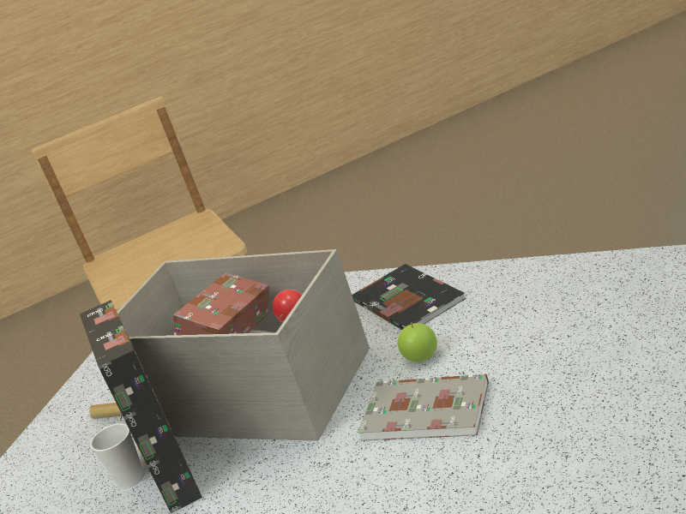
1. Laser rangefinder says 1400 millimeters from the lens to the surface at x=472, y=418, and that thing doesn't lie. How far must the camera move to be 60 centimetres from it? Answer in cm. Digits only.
80
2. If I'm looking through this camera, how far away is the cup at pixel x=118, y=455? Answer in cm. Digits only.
148
